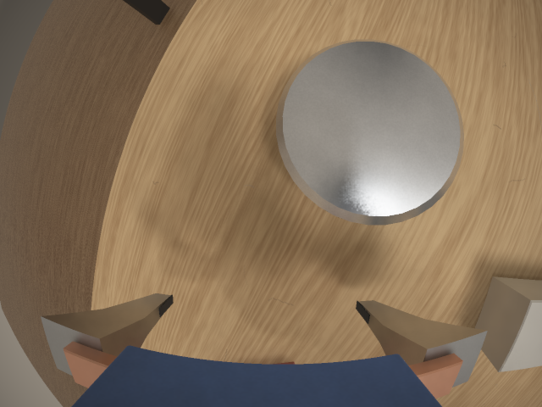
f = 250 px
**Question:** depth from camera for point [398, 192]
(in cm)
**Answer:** 8.9

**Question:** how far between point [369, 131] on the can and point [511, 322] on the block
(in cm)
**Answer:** 12.2

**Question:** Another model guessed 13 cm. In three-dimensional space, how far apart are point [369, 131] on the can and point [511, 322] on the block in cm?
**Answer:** 12.2

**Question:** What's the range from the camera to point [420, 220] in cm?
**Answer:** 11.7

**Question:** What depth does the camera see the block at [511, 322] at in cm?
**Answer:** 7.3

